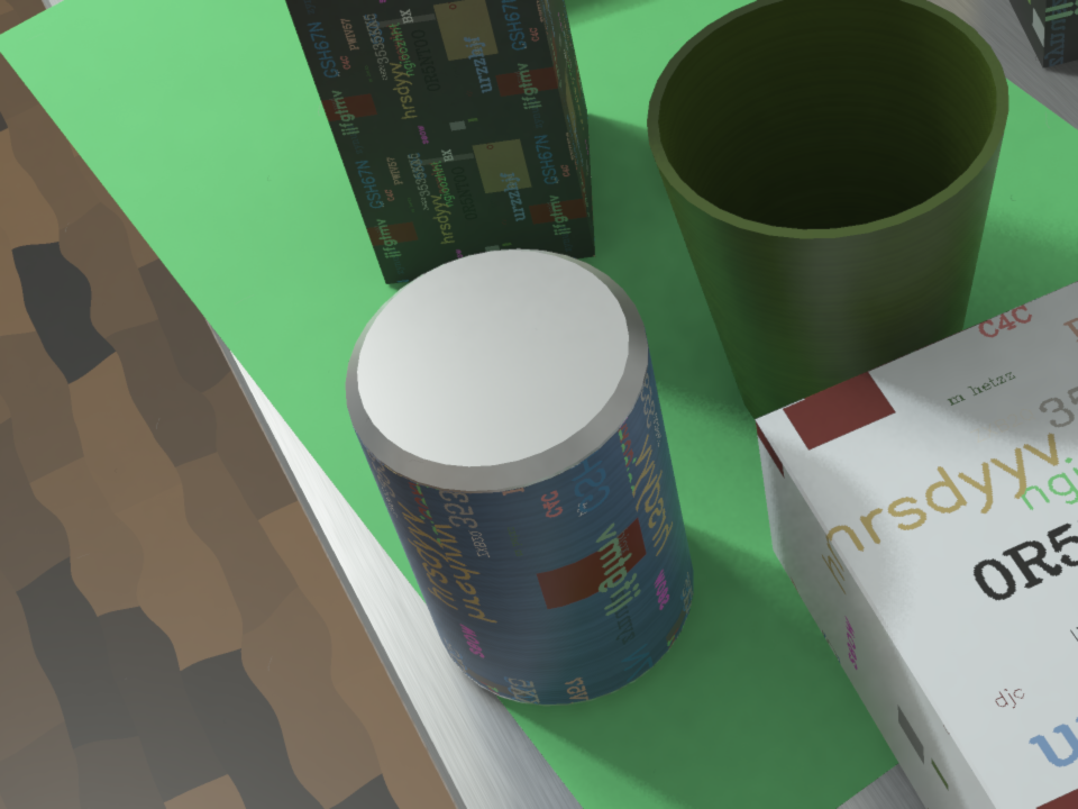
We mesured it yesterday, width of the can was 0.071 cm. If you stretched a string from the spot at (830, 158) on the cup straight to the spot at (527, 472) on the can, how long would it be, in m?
Roughly 0.171 m.
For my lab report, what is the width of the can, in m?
0.071 cm can't be right. It looks like about 0.071 m.
